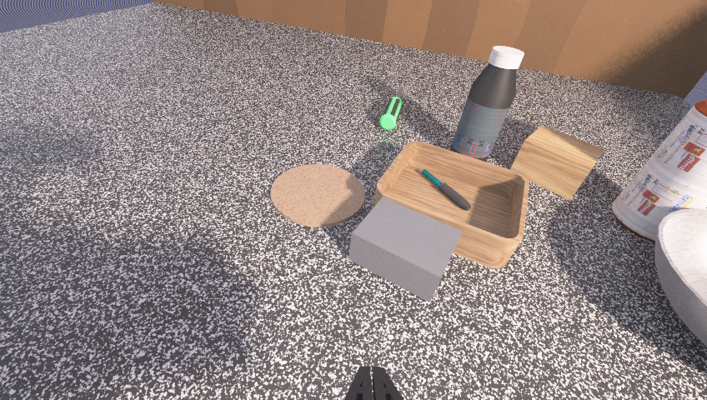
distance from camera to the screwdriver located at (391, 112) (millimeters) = 423
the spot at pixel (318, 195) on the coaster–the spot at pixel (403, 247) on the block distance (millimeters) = 111
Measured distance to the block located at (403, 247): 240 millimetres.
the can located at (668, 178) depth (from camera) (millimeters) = 288
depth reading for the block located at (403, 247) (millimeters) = 240
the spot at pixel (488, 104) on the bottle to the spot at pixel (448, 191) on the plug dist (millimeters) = 102
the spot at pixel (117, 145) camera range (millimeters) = 357
